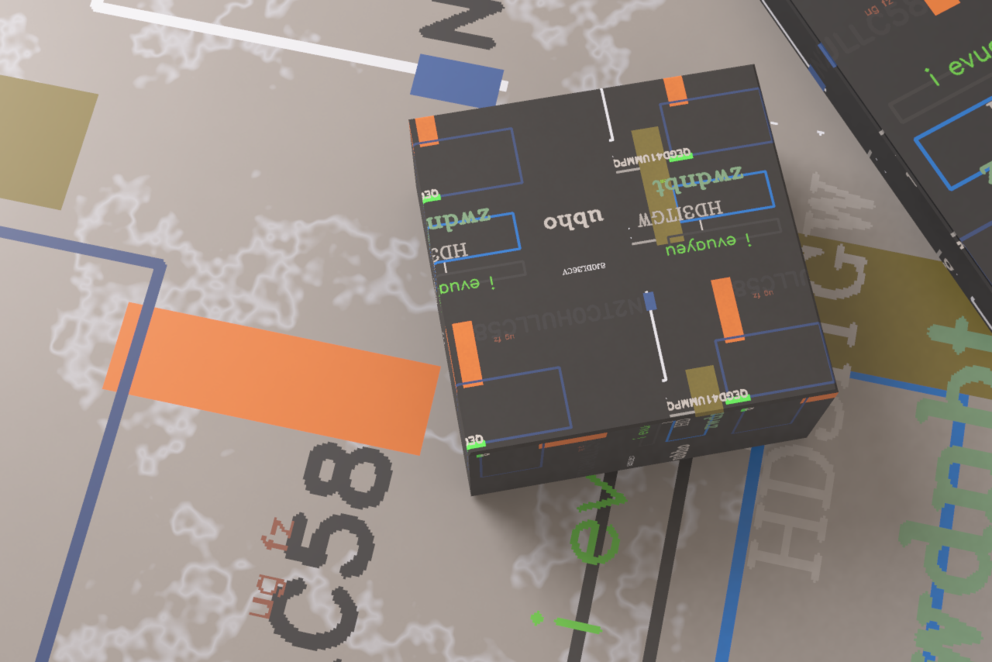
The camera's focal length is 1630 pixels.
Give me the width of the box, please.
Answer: Approx. 0.1 meters.
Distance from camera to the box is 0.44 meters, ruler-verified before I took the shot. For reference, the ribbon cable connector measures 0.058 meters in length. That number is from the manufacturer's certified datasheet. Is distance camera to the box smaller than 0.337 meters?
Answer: No.
